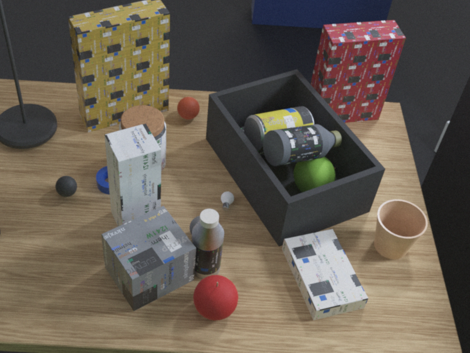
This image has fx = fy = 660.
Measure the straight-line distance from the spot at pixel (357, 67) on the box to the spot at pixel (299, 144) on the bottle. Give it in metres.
0.256
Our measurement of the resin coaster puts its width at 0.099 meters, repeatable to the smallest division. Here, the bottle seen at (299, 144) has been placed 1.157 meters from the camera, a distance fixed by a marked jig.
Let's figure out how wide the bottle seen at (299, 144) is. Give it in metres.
0.061
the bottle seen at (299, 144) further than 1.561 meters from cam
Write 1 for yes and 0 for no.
0
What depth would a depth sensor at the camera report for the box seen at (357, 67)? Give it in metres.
1.305
